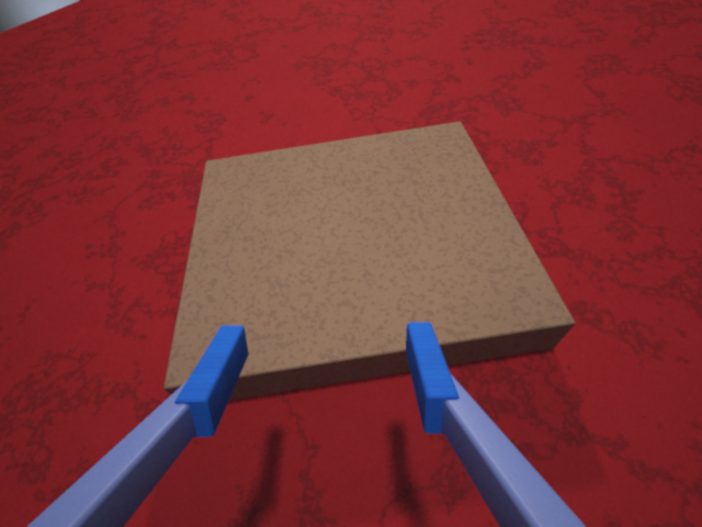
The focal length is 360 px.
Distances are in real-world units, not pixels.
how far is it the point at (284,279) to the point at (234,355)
12.3 cm
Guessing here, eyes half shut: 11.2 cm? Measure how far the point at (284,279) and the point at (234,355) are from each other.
12.3 cm
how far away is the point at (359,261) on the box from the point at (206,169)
17.7 cm
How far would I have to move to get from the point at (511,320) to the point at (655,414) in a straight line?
9.7 cm
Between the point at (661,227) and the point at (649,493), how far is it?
20 cm
